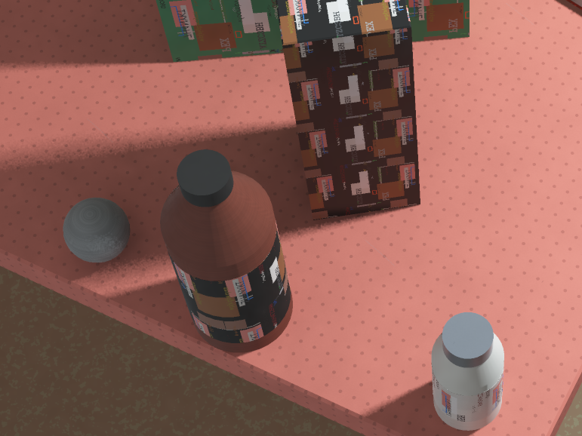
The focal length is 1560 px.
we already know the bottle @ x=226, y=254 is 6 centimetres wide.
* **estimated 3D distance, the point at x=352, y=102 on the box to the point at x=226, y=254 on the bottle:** 11 centimetres.
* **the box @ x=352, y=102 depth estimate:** 88 centimetres.
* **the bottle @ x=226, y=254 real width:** 6 centimetres.
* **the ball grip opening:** 4 centimetres.
